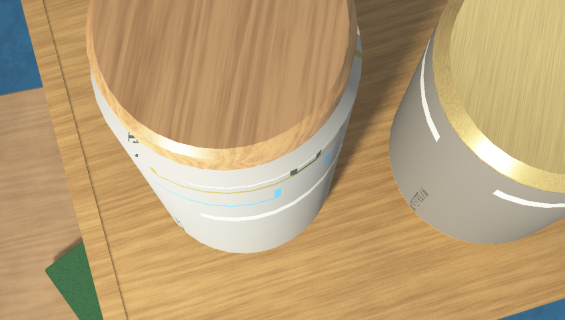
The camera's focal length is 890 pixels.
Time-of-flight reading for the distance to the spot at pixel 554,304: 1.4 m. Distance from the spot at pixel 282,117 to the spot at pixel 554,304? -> 1.343 m.
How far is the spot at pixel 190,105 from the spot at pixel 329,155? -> 0.039 m.
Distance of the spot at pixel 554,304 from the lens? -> 1.4 m.
